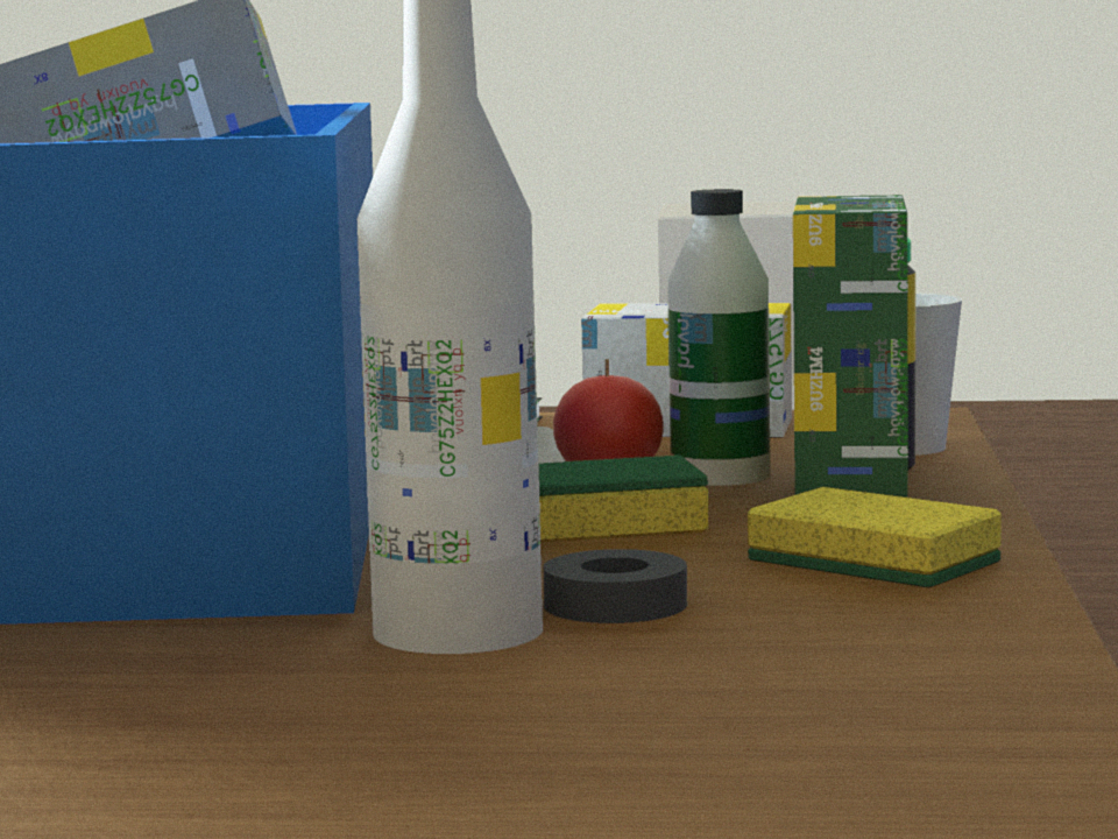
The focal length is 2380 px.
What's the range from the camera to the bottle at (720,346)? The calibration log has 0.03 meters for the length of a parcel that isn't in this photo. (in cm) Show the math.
Actual span: about 17.0 cm
Endpoints: (716, 189), (721, 485)
Apparent span = sqrt((721 - 716)^2 + (485 - 189)^2) = 296 px
Distance from the camera = focal length * actual span / apparent span = 2380 * 17.0 / 296 = 136.7 cm
